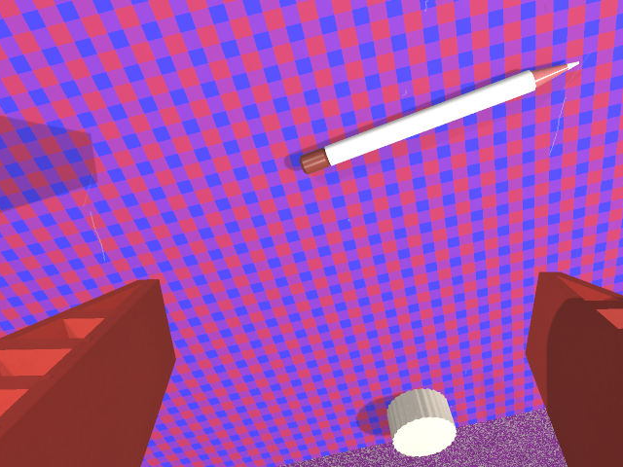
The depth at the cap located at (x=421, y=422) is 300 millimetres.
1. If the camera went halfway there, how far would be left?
Going by the figure you gave, it's 150 millimetres.
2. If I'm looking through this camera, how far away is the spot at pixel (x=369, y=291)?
268 millimetres from the camera.
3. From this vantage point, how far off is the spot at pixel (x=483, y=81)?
207 millimetres.
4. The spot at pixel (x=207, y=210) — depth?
The camera is 236 millimetres from the spot at pixel (x=207, y=210).
